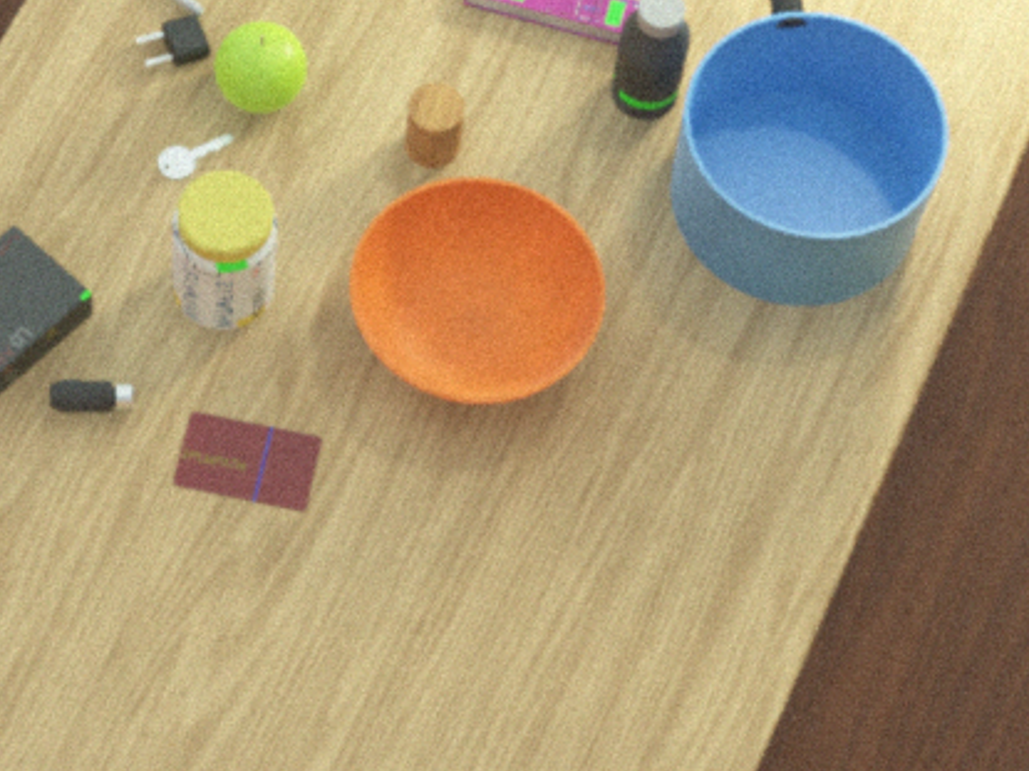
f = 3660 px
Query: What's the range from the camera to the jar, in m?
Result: 2.27 m
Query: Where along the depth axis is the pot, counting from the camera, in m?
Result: 2.45 m
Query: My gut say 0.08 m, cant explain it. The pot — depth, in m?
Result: 2.45 m
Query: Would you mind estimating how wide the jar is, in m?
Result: 0.06 m
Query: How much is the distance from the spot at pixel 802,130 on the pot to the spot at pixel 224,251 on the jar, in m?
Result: 0.43 m
